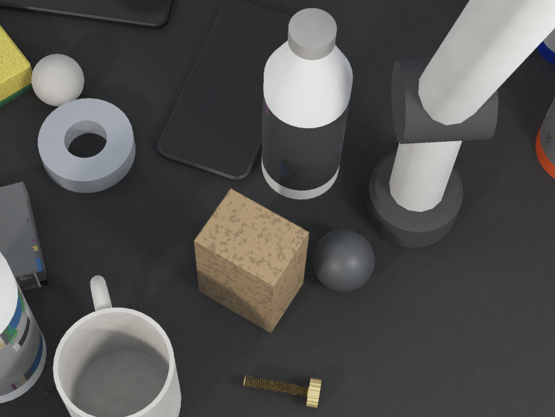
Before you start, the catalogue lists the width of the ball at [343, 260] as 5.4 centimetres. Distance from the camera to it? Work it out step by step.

Physical span: about 5.4 cm (as stated)
Endpoints: (312, 260), (374, 260)
Span in pixels = 374 - 312 = 62 px
Focal length: about 1120 px
Depth = focal length * physical span / span in pixels = 1120 * 5.4 / 62 = 97.5 cm
